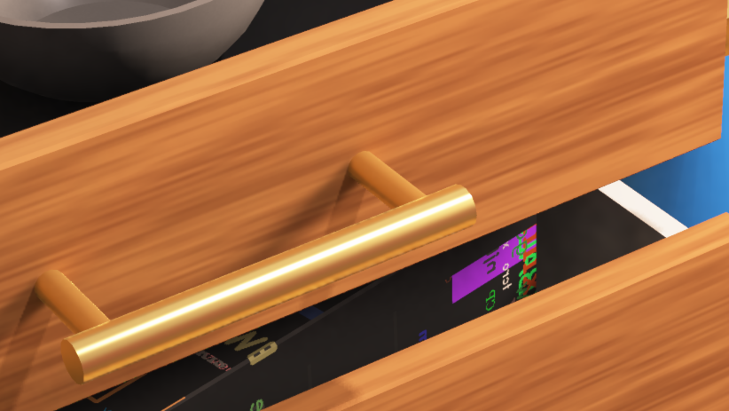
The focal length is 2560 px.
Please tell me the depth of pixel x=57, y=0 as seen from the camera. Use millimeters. Approximately 774 mm.
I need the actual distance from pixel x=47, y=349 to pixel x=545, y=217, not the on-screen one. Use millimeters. Somewhere around 223 mm.
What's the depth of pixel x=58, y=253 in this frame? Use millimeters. It's 596 mm away.
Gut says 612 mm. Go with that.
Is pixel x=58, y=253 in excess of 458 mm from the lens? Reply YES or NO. YES
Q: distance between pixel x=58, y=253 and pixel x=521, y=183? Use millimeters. Straight line: 137 mm.
